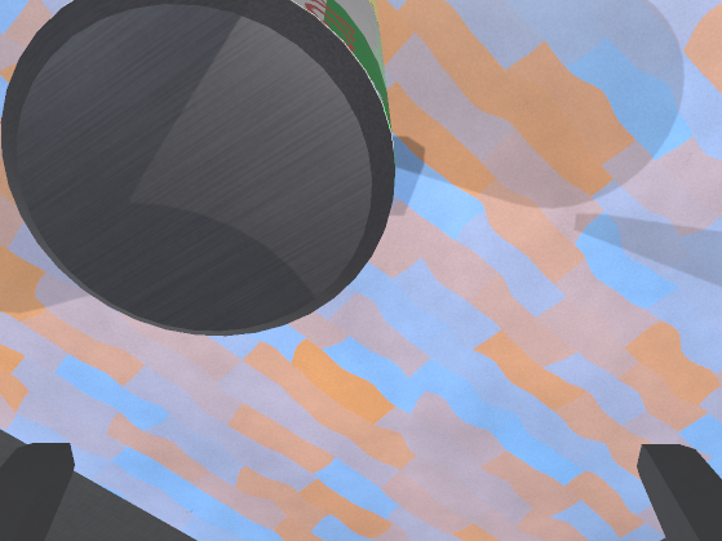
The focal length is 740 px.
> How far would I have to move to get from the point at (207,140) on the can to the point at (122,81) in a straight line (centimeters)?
Somewhere around 1.5 centimetres.
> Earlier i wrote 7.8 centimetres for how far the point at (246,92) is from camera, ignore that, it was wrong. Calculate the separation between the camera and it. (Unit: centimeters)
11.4 centimetres.
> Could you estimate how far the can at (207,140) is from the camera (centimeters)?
About 11.8 centimetres.
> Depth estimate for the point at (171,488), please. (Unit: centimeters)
33 centimetres.
